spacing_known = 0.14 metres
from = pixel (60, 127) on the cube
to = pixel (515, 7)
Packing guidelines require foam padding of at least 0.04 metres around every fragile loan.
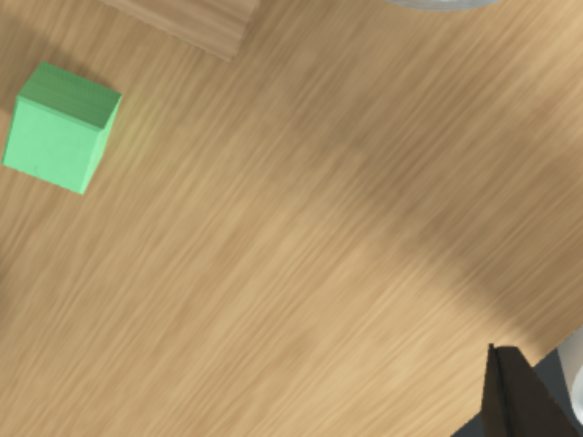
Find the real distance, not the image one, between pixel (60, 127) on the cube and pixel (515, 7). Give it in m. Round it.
0.14 metres

